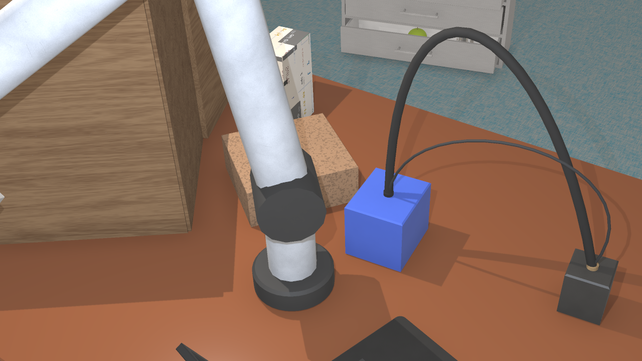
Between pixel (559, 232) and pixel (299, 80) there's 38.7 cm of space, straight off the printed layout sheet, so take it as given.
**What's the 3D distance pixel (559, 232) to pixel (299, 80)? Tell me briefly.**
38.7 cm, going by the figure you gave.

